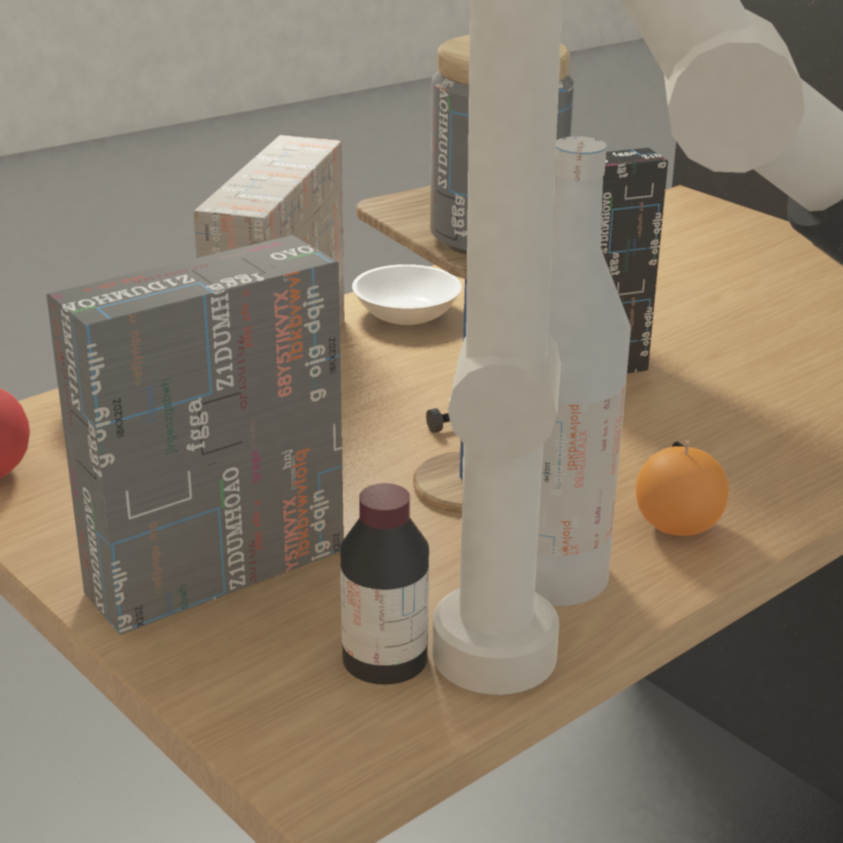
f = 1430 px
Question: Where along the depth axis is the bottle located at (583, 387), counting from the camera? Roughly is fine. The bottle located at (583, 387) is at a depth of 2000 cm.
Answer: I think there's been a mix-up: it looks like 87 cm, not 2000 cm.

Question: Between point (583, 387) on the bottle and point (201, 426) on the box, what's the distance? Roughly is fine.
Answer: 24 cm

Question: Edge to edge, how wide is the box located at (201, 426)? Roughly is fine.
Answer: 18 cm

